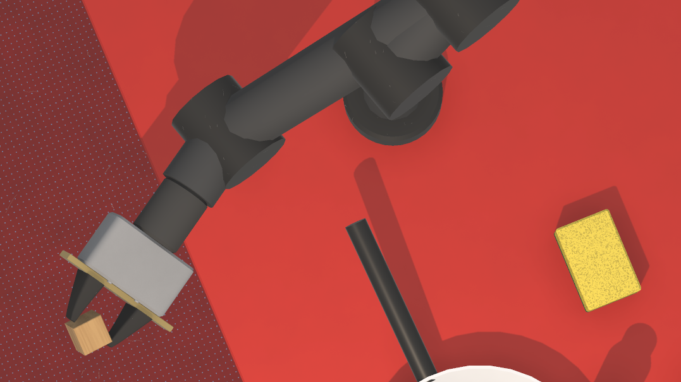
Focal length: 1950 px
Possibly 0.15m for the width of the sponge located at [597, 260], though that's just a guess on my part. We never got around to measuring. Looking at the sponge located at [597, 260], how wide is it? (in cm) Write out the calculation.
Depth: about 192.9 cm
Opposite edges: (569, 271), (624, 249)
Apparent size = sqrt((624 - 569)^2 + (271 - 249)^2) = 59 px
Actual size = depth * apparent size / focal length = 192.9 * 59 / 1950 = 5.8 cm
